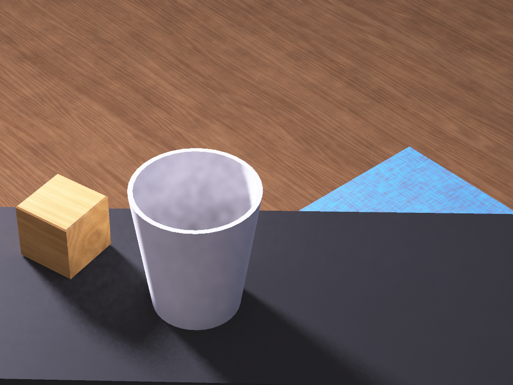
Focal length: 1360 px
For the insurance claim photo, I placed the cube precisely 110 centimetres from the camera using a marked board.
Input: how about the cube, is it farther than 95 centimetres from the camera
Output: Yes
